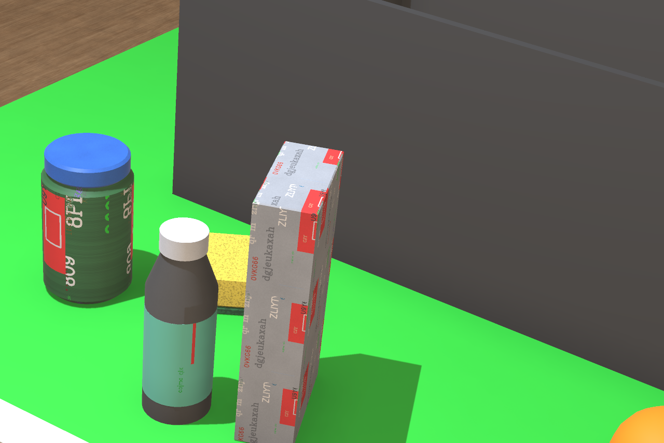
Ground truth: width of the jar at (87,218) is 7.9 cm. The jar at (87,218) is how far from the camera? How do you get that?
True size = 7.9 cm (your figure)
Edge pixels: (42, 218), (133, 218)
Apparent size = 133 - 42 = 91 px
Focal length ~ 1180 px
Depth = focal length * true size / apparent size = 1180 * 7.9 / 91 = 102.4 cm
